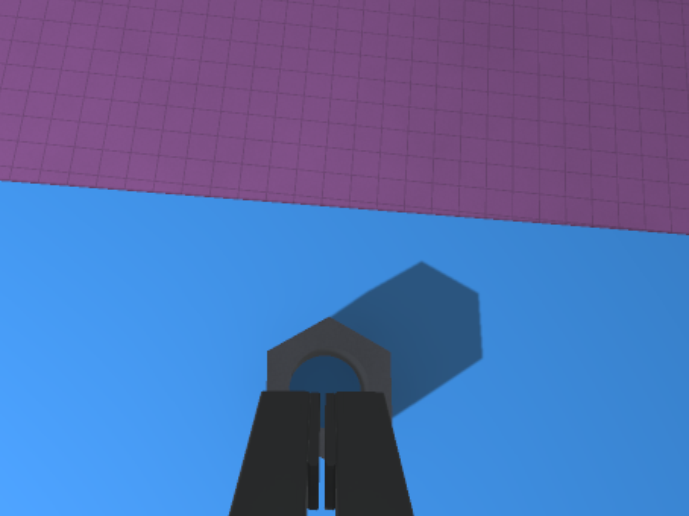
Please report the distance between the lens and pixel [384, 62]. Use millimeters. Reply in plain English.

The camera is 204 mm from pixel [384, 62].

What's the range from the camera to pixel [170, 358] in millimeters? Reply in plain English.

The camera is 171 mm from pixel [170, 358].

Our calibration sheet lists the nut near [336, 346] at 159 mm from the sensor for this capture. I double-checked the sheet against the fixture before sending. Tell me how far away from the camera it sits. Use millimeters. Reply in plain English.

It's 159 mm away.

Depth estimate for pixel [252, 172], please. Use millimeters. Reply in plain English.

It's 189 mm away.

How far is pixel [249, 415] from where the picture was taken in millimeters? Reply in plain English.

Depth: 168 mm.

